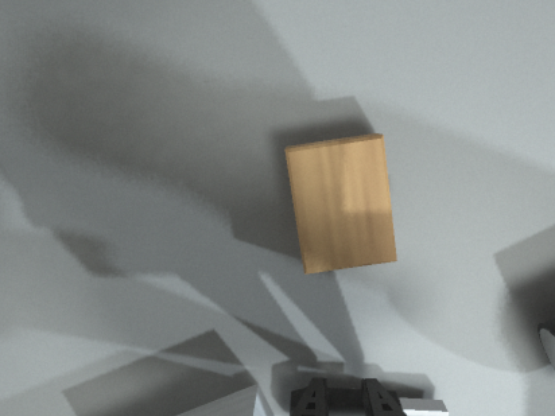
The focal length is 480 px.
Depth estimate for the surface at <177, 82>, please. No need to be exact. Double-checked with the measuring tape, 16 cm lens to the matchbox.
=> 14 cm.
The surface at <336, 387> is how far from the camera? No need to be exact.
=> 16 cm.
